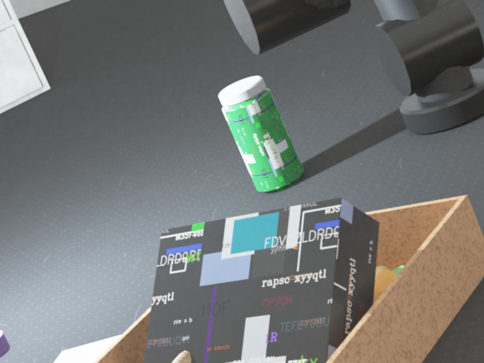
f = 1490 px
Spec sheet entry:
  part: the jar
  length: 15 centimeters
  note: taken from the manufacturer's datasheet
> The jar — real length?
15 centimeters
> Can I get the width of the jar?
7 centimeters
